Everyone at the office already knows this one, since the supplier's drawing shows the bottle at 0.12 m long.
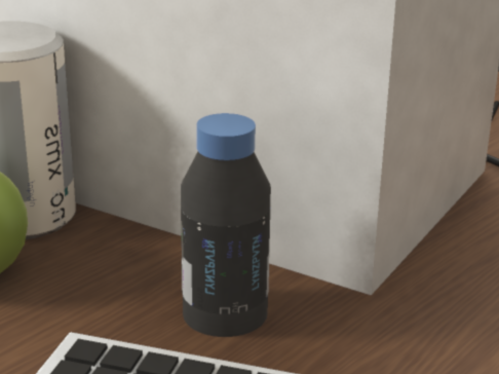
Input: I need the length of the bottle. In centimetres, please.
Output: 12 centimeters.
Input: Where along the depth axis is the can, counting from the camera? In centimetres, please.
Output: The depth is 59.2 centimeters.
